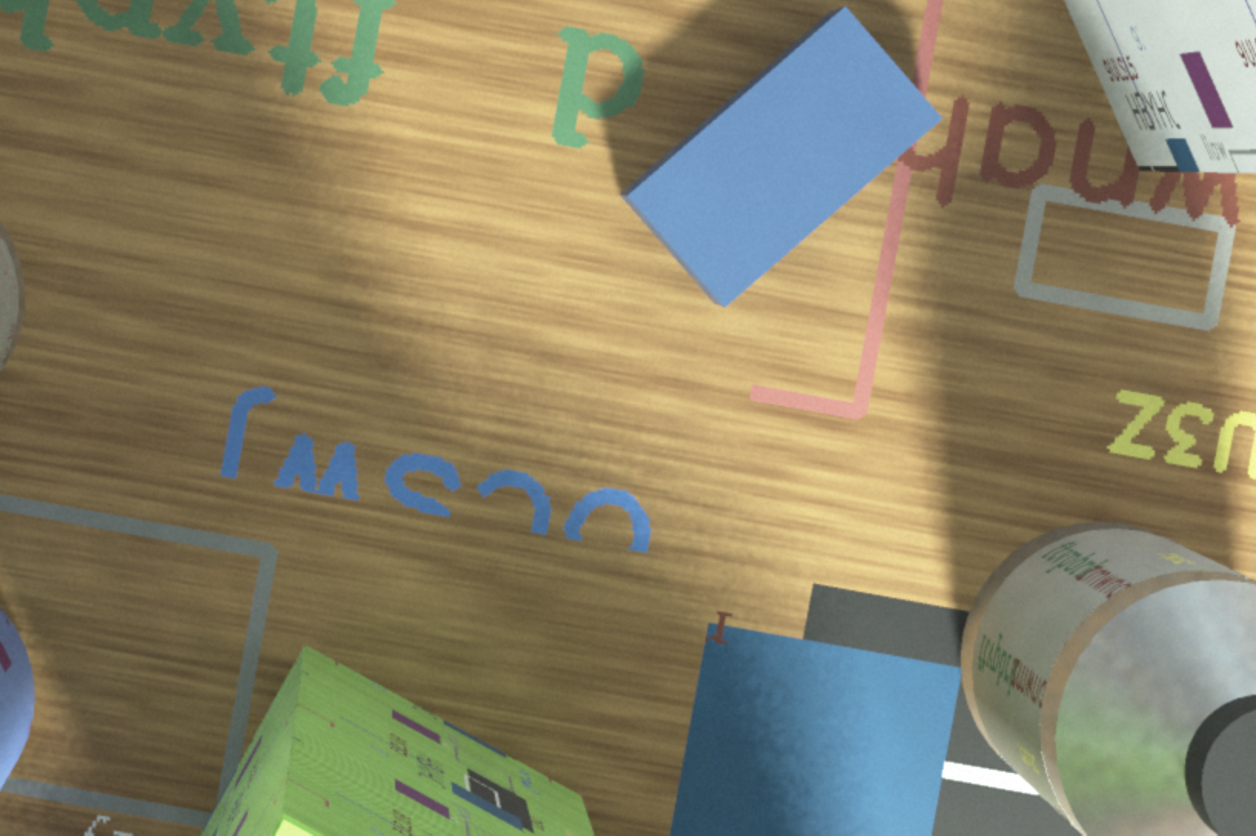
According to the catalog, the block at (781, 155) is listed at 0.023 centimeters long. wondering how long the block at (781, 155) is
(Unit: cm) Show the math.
0.023 centimeters can't be right, so I'll go by the picture.
Distance ≈ 73.4 cm
Endpoints: (671, 252), (891, 60)
Size in pixels = √((891 - 671)² + (252 - 60)²) = 292 px
Focal length ≈ 3200 px
Real size = distance · size in pixels / focal length = 73.4 · 292 / 3200 = 6.7 cm
